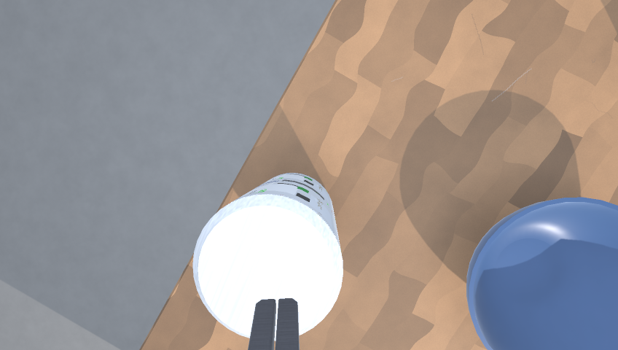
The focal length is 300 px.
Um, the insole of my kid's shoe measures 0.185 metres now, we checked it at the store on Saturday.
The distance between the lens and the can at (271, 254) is 0.124 metres.
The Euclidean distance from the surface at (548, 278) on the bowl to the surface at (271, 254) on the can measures 0.242 metres.
